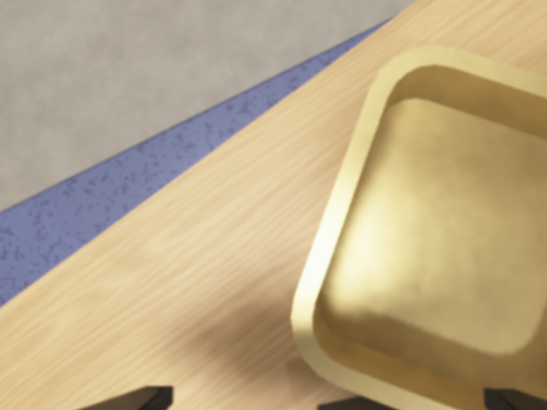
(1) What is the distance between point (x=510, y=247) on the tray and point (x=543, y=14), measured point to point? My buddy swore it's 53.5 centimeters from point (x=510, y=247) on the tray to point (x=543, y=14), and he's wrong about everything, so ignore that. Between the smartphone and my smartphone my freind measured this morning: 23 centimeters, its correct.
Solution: 10.1 centimeters
